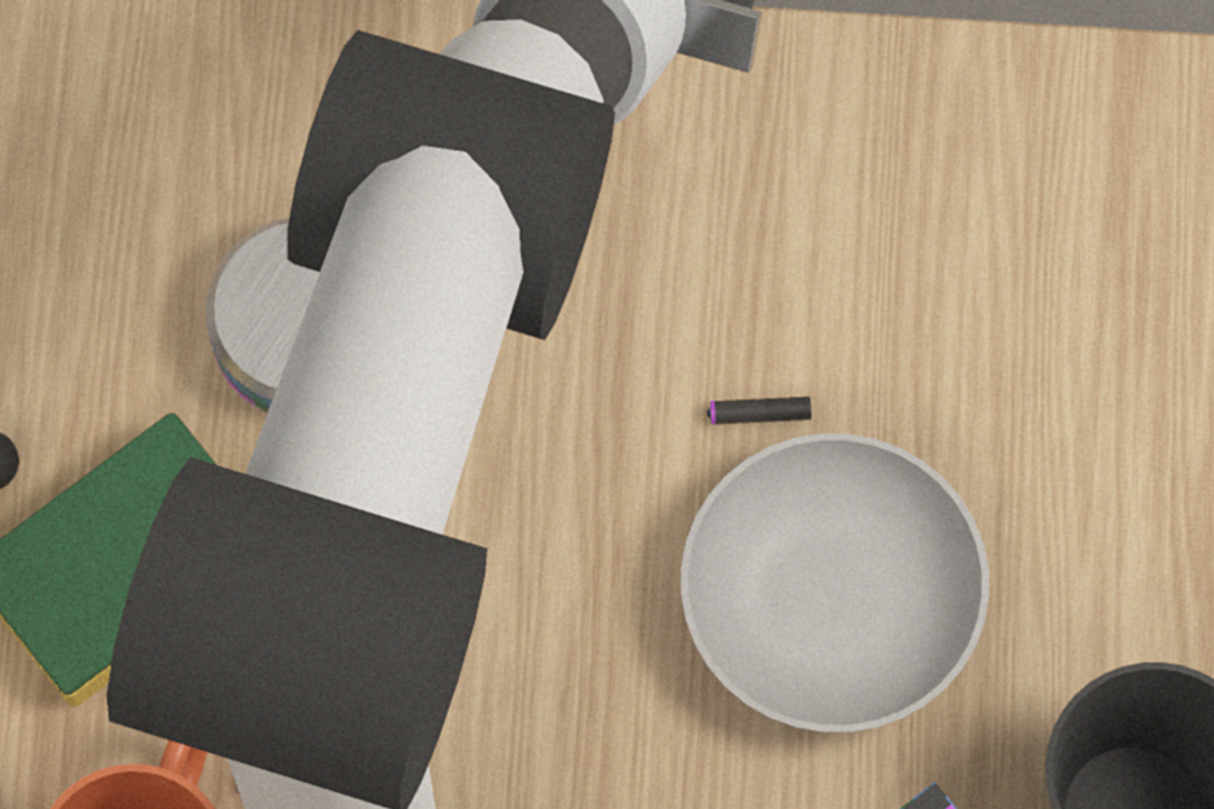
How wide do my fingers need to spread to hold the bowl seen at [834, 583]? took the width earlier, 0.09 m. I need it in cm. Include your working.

True size = 9.0 cm (as stated)
No estimate is needed, so the answer is 9.0 cm.
